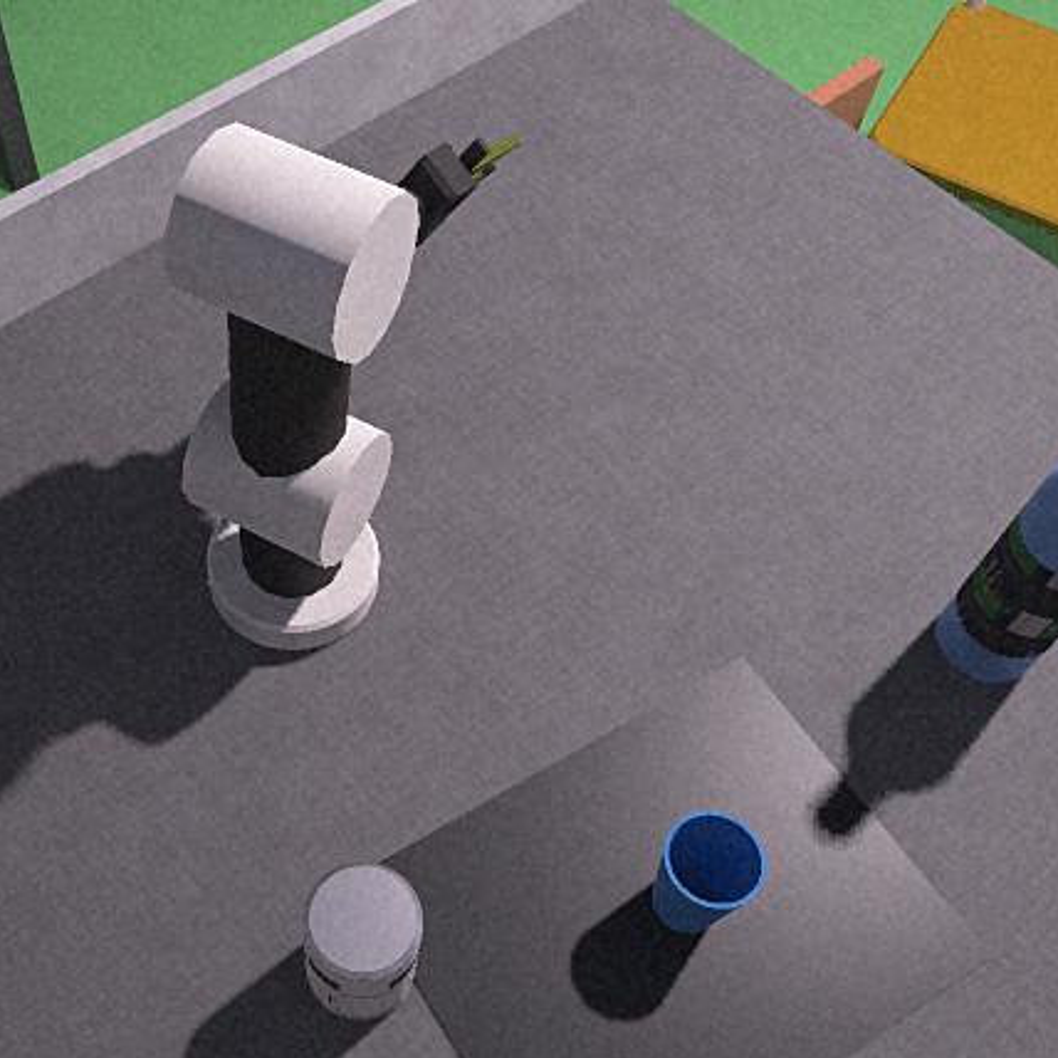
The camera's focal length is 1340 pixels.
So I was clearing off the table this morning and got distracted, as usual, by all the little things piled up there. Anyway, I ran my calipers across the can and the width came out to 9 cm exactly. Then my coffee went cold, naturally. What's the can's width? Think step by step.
True span = 9.0 cm (your figure)
There's nothing to calculate: the width is 9.0 cm.
